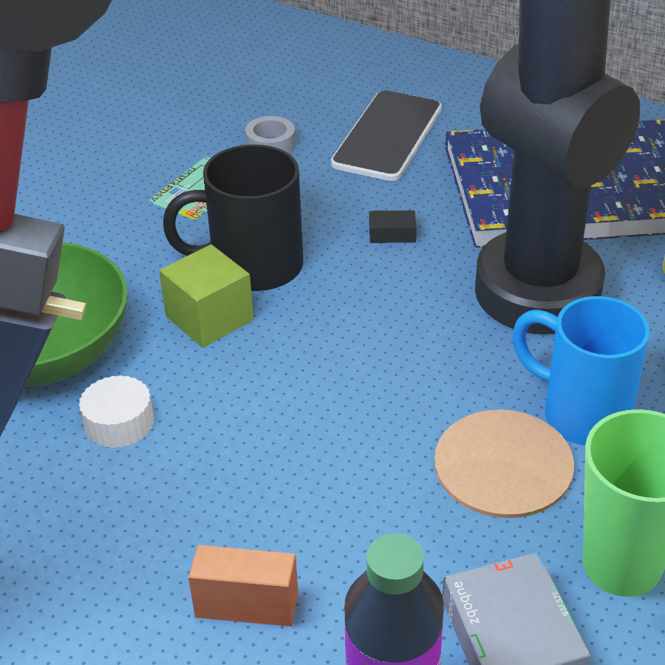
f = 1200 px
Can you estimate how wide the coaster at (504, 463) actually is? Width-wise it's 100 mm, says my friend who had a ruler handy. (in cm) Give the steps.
Physical size ≈ 10.0 cm (given)
So the width is 10.0 cm.
